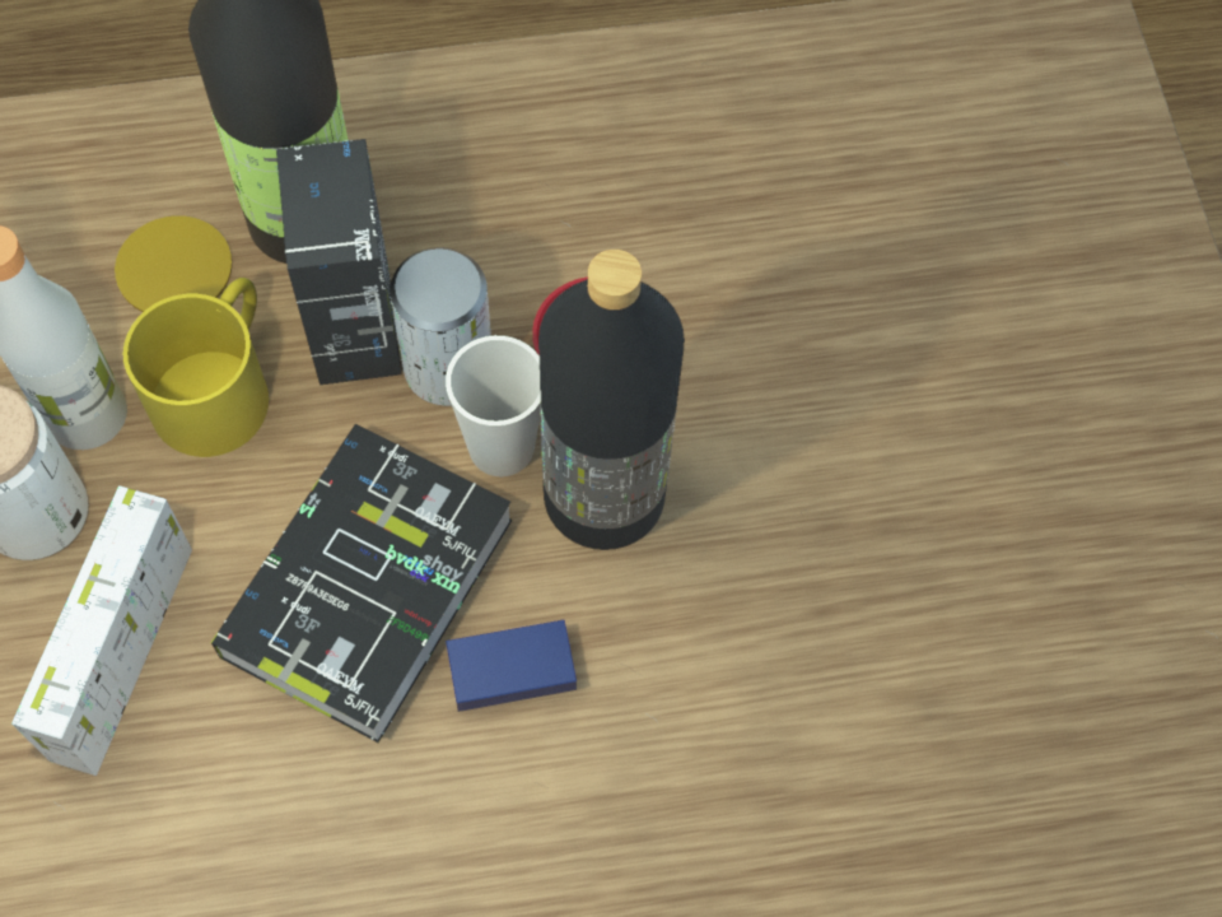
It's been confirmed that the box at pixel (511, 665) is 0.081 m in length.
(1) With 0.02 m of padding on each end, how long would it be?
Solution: 0.121 m
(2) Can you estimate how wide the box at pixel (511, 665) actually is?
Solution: around 0.048 m
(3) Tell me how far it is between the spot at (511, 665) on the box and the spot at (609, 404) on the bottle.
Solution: around 0.24 m
